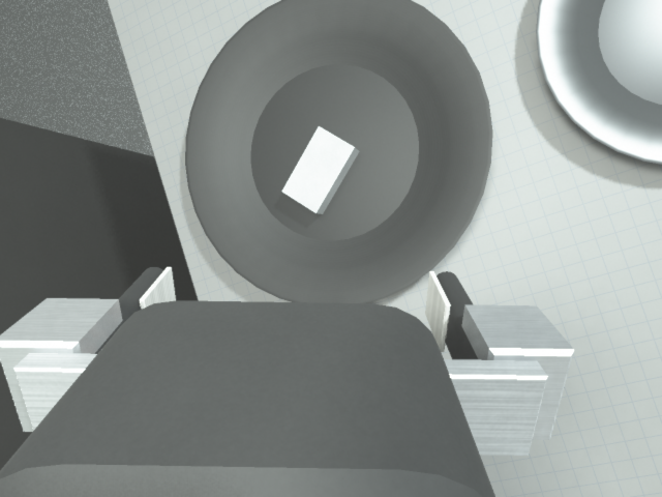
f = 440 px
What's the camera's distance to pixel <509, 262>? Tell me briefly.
Pixel <509, 262> is at a depth of 356 mm.
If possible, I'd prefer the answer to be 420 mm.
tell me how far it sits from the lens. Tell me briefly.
Pixel <509, 262> is at a depth of 356 mm.
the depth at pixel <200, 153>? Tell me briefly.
The range from the camera to pixel <200, 153> is 408 mm.
